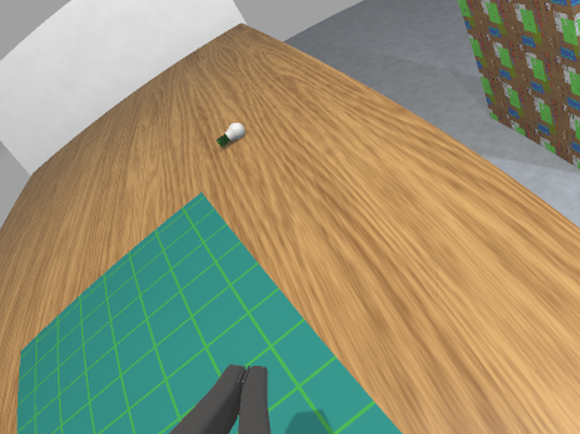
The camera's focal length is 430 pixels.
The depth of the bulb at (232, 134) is 18.9 in.
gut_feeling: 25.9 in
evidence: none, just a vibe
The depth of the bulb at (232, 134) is 18.9 in.
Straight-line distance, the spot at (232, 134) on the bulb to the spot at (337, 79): 5.5 in.
